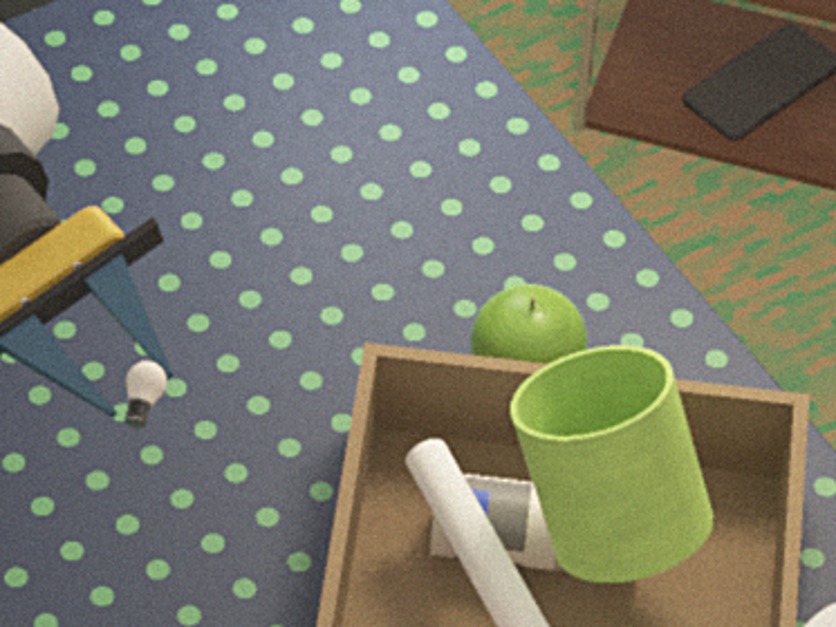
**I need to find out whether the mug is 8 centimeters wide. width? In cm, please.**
9 centimeters

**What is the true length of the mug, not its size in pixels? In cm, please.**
13 centimeters

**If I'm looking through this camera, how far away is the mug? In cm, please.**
180 centimeters

